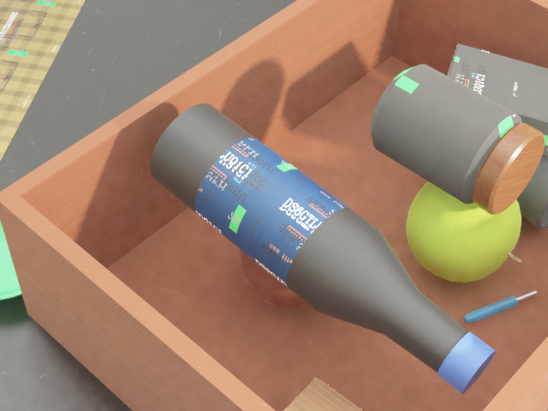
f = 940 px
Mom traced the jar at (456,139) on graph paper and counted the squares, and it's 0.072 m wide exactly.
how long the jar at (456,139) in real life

0.123 m.

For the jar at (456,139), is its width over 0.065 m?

Yep

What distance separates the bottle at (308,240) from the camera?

The camera is 0.61 m from the bottle at (308,240).

